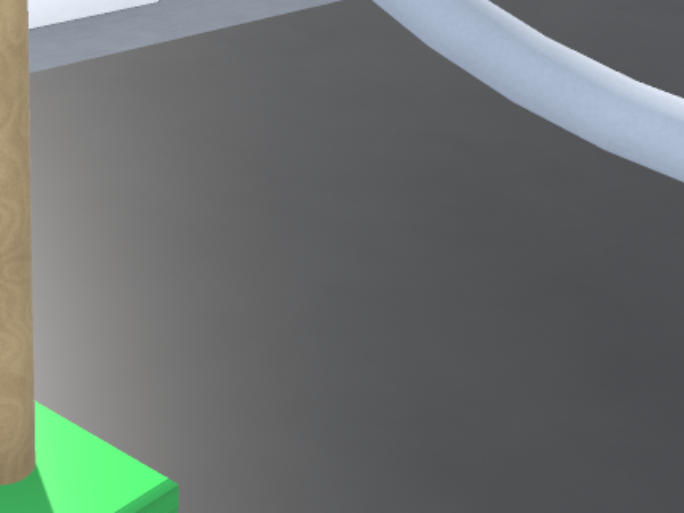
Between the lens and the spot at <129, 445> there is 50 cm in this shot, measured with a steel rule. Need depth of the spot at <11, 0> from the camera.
roughly 38.2 cm
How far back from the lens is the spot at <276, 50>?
roughly 84.1 cm
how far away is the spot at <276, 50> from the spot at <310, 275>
roughly 26.3 cm
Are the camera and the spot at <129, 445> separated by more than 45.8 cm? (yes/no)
yes
